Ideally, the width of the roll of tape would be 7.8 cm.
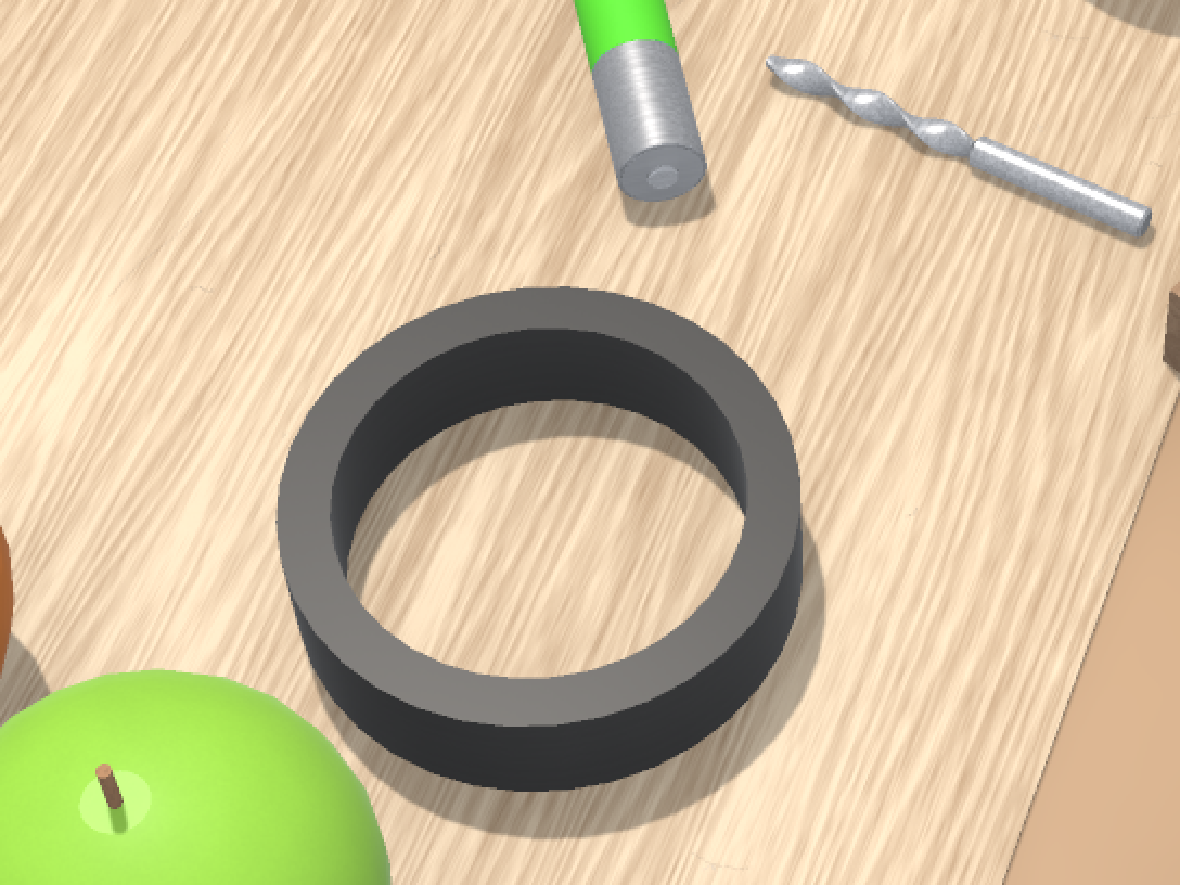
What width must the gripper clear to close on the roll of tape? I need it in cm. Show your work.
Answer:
Depth ≈ 64.8 cm
Edge pixels: (278, 539), (801, 539)
Size in pixels = 801 − 278 = 523 px
Focal length ≈ 3580 px
Real size = depth × size in pixels ÷ focal length = 64.8 × 523 ÷ 3580 = 9.5 cm
